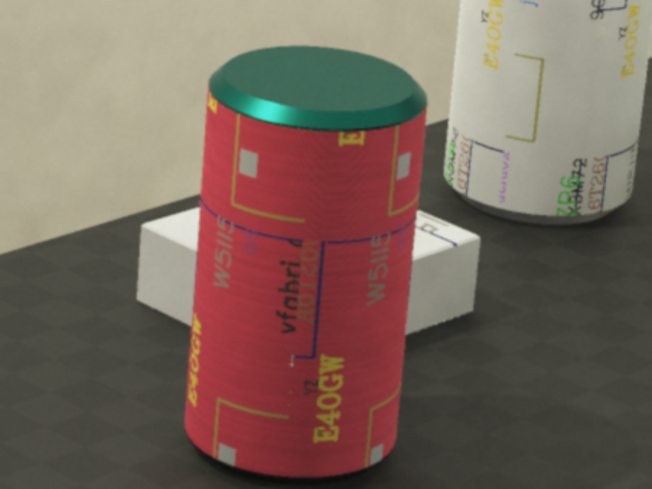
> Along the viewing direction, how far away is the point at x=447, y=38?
around 1733 mm
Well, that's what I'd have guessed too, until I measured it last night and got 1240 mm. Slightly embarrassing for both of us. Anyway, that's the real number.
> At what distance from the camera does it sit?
1240 mm
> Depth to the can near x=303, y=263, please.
around 668 mm
